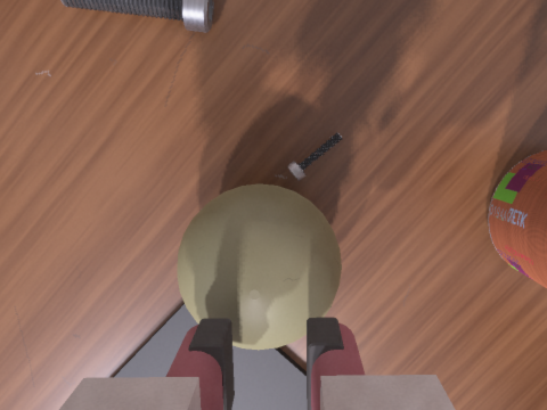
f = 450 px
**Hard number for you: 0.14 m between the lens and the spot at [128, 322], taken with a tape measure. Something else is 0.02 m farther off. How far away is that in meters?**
0.16

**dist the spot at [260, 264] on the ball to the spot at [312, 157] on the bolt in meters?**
0.044

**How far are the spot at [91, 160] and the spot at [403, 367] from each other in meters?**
0.114

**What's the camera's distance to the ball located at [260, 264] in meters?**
0.094

